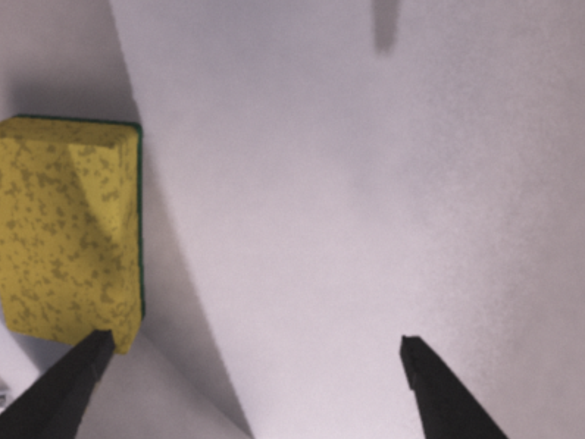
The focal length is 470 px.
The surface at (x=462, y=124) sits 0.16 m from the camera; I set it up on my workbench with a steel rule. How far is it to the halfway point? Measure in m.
0.08 m.

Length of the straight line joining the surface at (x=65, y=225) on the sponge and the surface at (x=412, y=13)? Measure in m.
0.136 m.

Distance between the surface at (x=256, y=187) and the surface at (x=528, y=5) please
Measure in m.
0.12 m.

